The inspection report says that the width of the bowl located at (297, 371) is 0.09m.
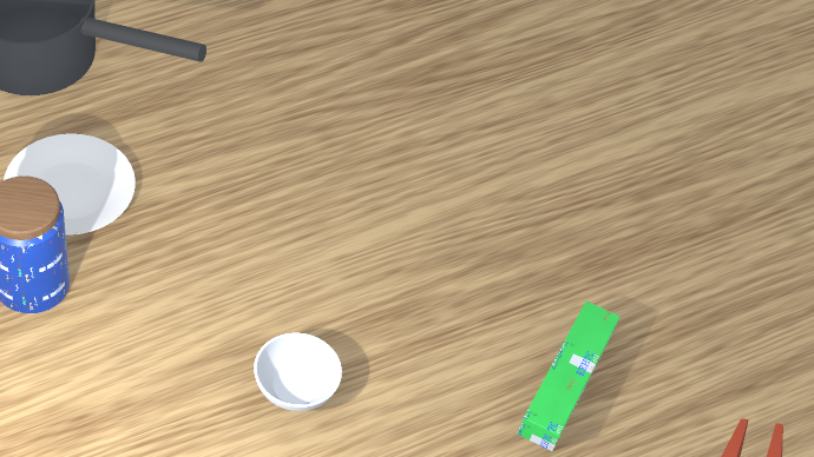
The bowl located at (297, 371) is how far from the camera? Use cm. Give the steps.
Actual size = 9.0 cm (your figure)
Edge pixels: (267, 341), (326, 399)
Apparent size = sqrt((326 - 267)^2 + (399 - 341)^2) = 83 px
Focal length: about 1420 px
Depth = focal length * actual size / apparent size = 1420 * 9.0 / 83 = 154.0 cm
